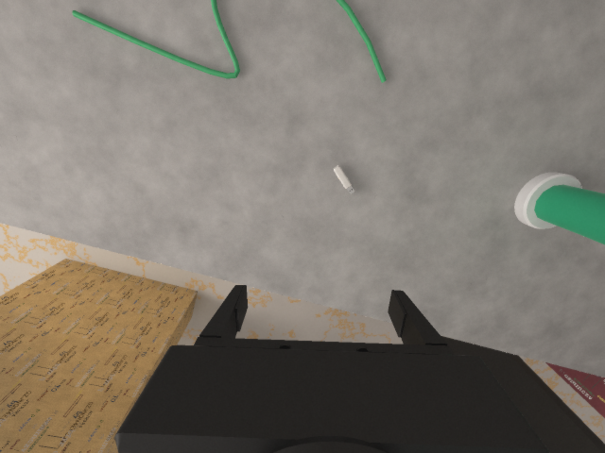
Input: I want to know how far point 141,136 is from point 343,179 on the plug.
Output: About 11.7in
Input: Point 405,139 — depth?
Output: About 14.8in
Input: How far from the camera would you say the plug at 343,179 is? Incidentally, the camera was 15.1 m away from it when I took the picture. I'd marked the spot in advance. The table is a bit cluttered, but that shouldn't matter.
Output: 15.1 m can't be right. It looks like about 15.1in.
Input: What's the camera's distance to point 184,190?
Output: About 15.5in
